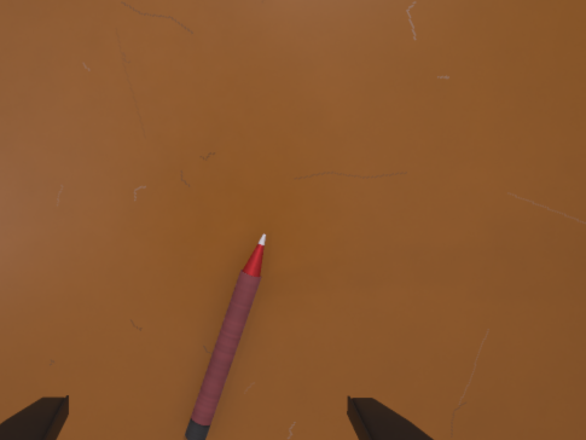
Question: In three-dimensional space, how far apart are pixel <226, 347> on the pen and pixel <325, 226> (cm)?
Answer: 6.5 cm

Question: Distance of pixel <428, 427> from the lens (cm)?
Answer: The depth is 27.7 cm.

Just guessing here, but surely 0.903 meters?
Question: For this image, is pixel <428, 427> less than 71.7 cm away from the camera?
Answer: Yes

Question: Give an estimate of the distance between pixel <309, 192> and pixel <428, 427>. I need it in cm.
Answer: 11.3 cm or so.

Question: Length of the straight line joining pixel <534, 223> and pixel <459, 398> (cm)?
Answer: They're about 8 cm apart.

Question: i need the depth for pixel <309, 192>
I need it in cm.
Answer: Somewhere near 26 cm.

